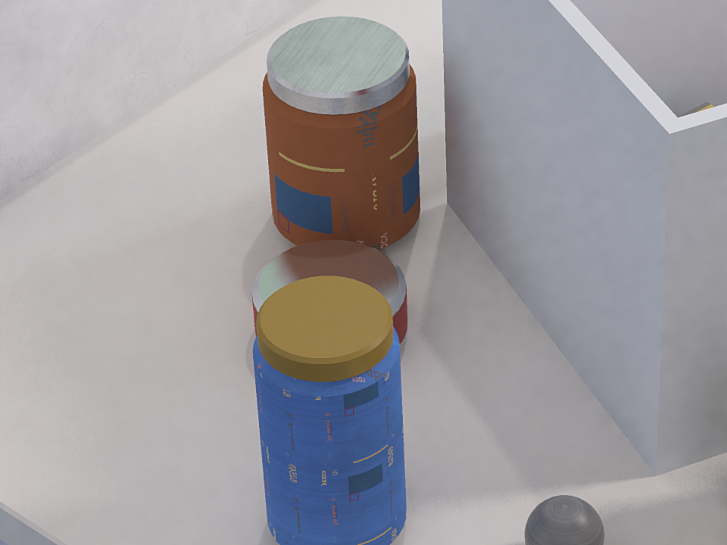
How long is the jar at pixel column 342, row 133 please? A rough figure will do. About 13cm.
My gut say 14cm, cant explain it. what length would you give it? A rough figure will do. It's 13cm long.
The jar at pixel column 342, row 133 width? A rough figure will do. Approximately 9cm.
